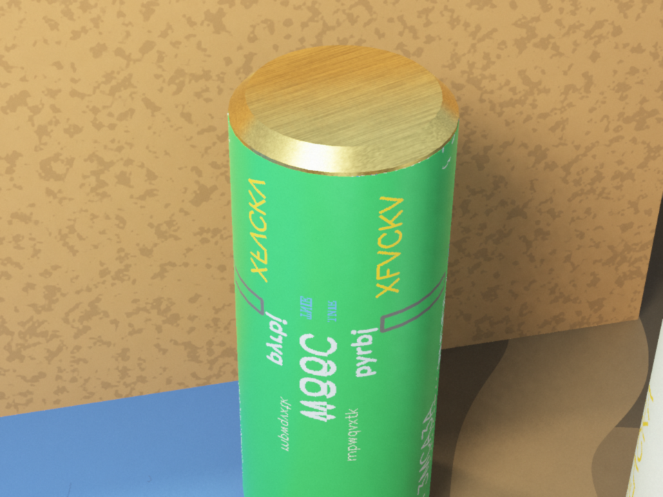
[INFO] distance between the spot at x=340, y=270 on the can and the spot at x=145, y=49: 88 mm
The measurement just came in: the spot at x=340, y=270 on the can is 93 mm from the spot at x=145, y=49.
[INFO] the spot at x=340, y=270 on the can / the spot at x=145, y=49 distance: 93 mm
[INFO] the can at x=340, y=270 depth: 325 mm
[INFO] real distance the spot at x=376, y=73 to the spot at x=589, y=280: 160 mm
